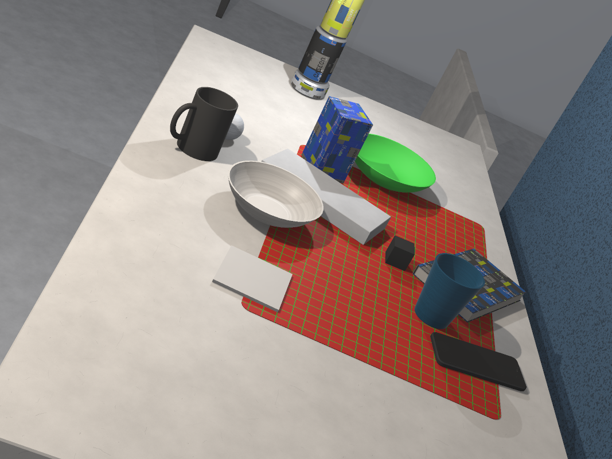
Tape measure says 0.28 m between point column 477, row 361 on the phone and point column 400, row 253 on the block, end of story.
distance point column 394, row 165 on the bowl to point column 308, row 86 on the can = 0.341 m.
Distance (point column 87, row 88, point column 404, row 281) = 2.469 m.
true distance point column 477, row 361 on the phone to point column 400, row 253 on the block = 0.28 m.
